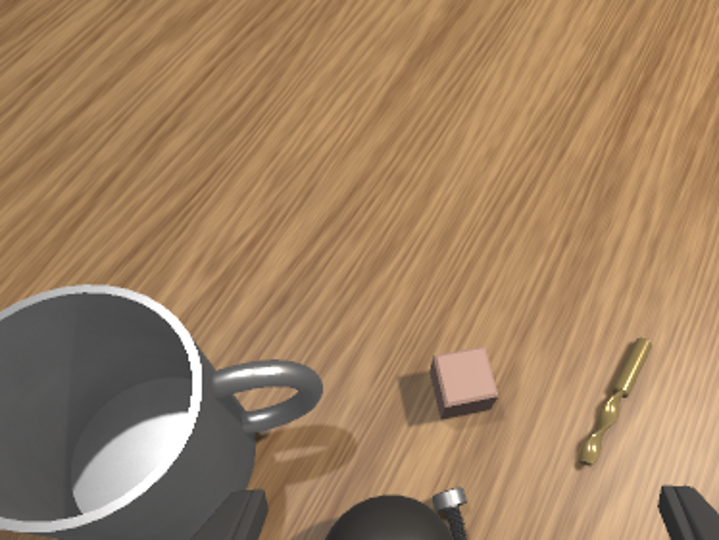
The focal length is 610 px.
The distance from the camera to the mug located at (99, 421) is 299 millimeters.
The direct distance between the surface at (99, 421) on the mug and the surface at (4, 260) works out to 106 millimeters.
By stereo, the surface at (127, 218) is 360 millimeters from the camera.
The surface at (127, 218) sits 360 millimeters from the camera.
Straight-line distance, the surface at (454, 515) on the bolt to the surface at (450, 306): 111 millimeters.
